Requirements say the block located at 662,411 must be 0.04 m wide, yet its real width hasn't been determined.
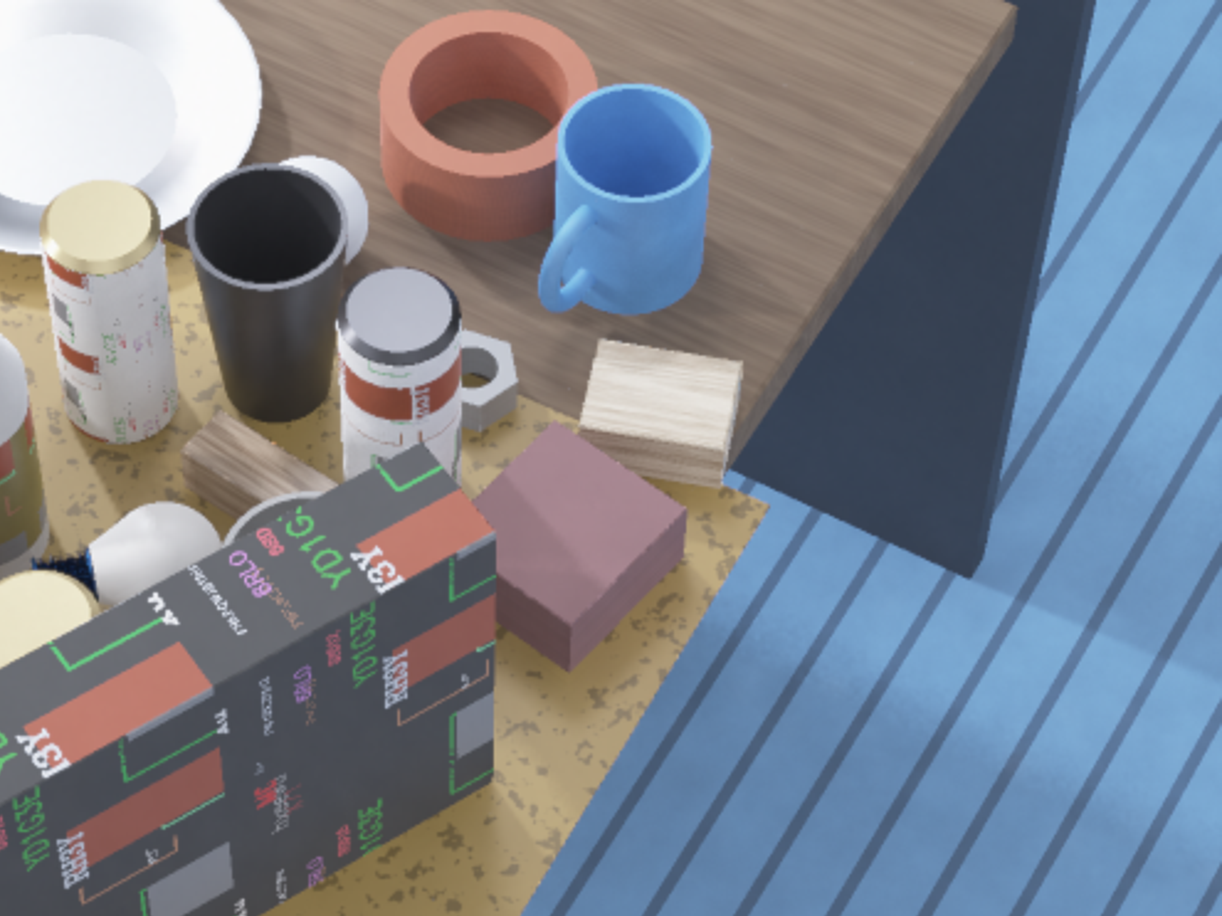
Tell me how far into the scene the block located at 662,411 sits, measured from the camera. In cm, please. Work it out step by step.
Physical span ≈ 6.7 cm
Edges: (585, 401), (731, 425)
Span in the image = √((731 - 585)² + (425 - 401)²) = 148 px
Focal length ≈ 3840 px
Depth = focal length × physical span / span in the image = 3840 × 6.7 / 148 = 173.8 cm
